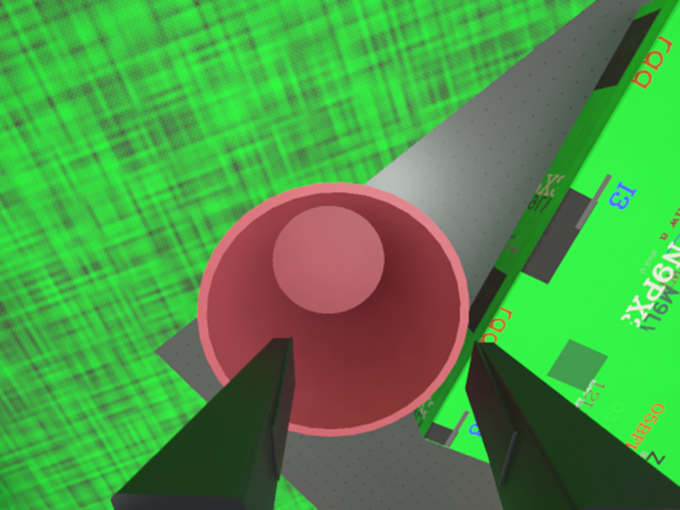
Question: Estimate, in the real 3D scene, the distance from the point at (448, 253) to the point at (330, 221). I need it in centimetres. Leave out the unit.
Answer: 8.3

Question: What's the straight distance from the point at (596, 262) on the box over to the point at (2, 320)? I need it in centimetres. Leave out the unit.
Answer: 30.2

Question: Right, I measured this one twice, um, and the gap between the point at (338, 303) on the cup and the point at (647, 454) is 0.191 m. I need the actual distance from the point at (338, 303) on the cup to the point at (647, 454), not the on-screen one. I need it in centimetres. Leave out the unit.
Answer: 19.1

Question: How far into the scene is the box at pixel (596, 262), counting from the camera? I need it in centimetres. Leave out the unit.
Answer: 19.1

